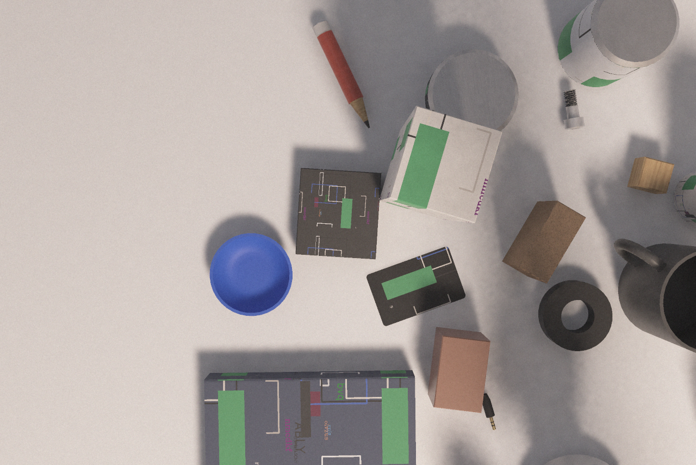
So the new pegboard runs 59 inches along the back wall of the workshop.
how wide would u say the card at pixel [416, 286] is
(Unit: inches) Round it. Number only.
2
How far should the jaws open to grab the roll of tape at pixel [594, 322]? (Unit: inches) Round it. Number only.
3
